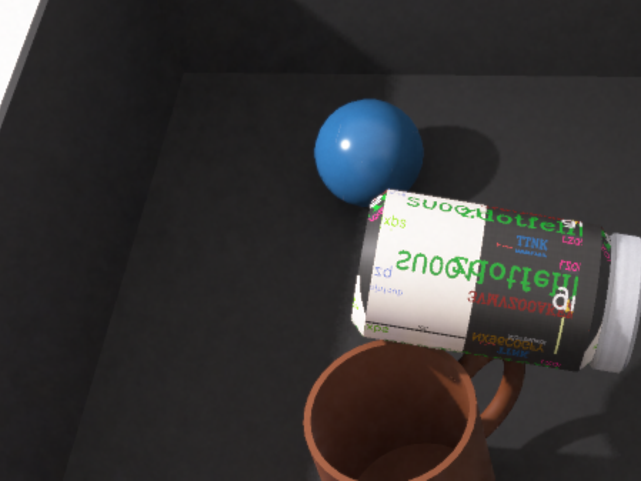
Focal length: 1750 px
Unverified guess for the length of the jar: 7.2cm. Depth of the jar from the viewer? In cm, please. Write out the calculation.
True span ≈ 11.8 cm
Endpoints: (360, 260), (640, 307)
Span in pixels = √((640 − 360)² + (307 − 260)²) = 284 px
Depth = focal length × true span ÷ span in pixels = 1750 × 11.8 ÷ 284 = 72.7 cm
